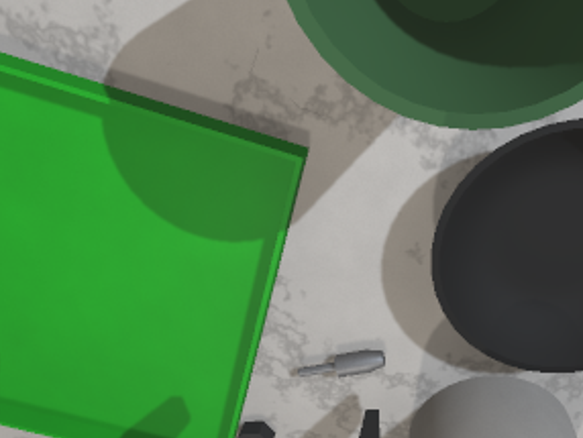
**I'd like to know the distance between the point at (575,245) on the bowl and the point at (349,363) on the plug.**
10.5 cm.

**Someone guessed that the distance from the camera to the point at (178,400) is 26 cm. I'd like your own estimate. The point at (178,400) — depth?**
26.1 cm.

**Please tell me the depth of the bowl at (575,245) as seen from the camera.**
19.1 cm.

